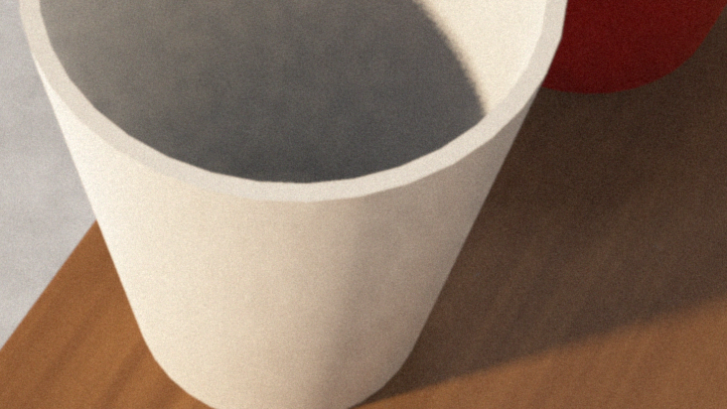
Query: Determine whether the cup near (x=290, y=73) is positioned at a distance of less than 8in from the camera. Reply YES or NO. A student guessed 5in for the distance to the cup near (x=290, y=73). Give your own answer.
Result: NO
